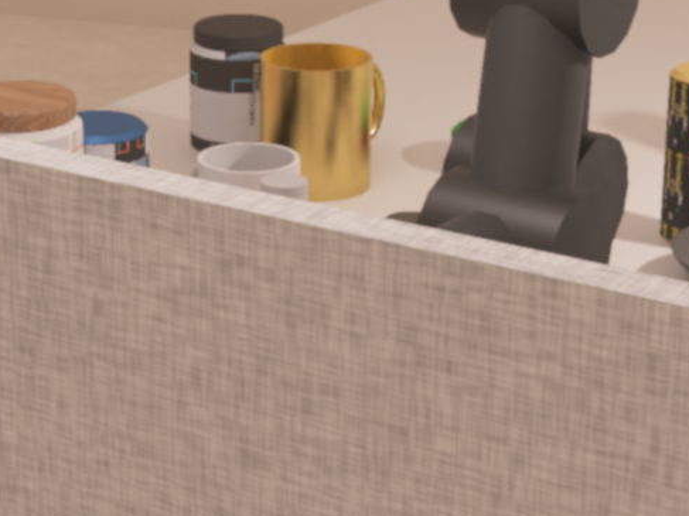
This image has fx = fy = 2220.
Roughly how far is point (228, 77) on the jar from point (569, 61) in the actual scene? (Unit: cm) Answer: Approximately 70.4 centimetres.
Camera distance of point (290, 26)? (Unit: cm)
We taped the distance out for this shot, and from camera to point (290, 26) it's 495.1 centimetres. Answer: 495.1 centimetres.
